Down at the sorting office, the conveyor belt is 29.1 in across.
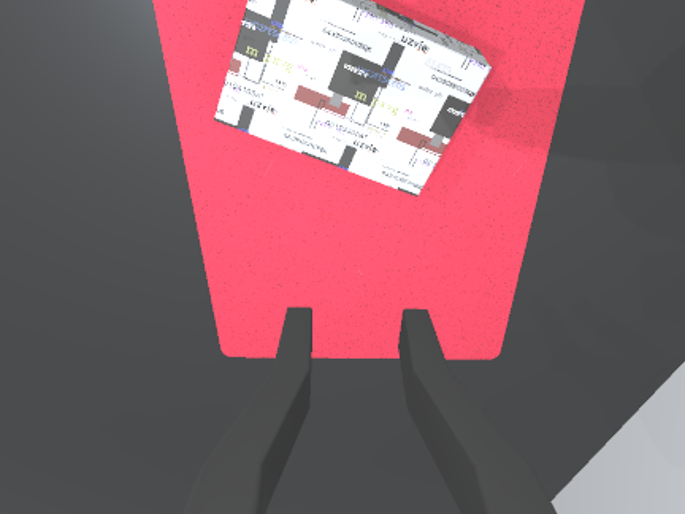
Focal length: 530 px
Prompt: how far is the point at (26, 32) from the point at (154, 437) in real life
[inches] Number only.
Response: 15.8

